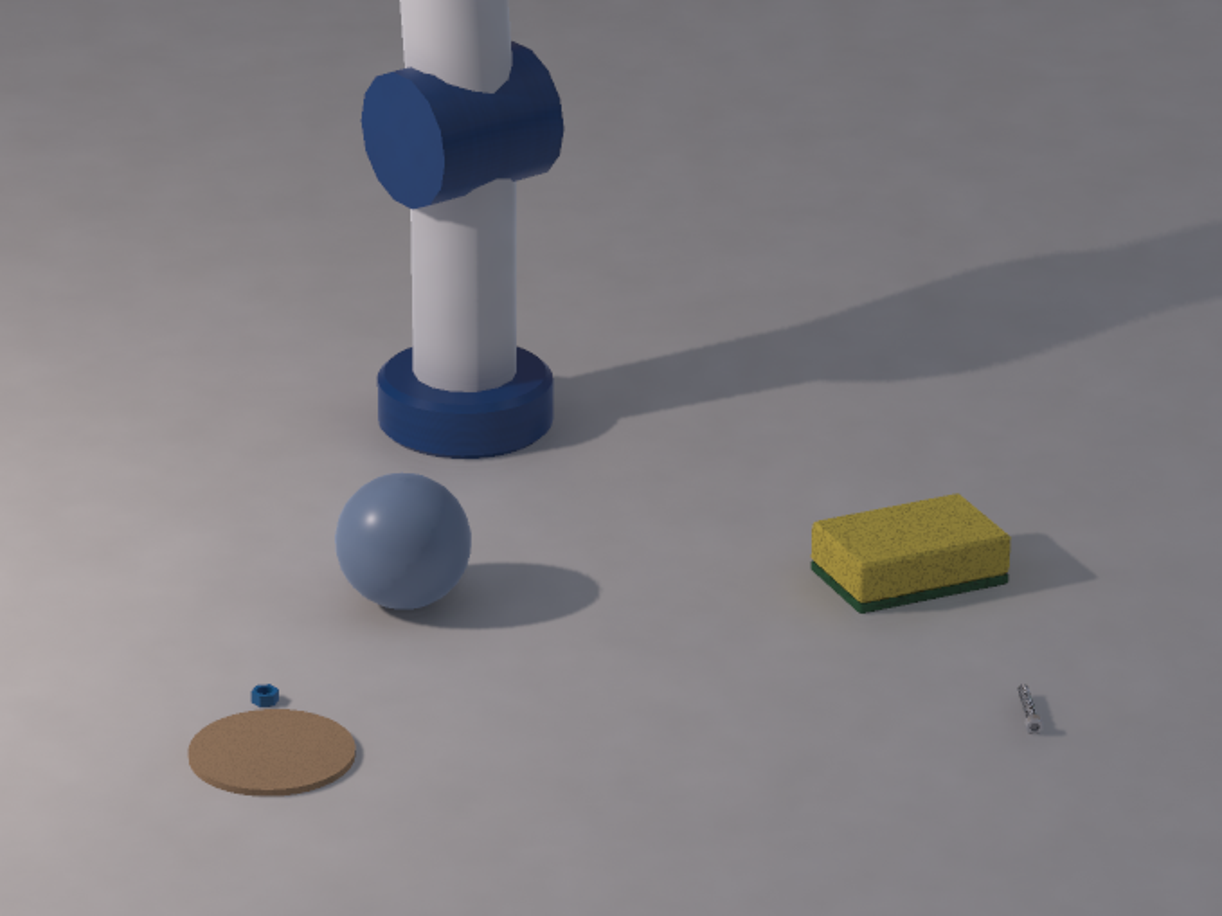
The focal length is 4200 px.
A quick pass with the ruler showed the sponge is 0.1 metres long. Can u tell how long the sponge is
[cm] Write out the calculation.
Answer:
Actual size = 10.0 cm (as stated)
There's nothing to calculate: the length is 10.0 cm.
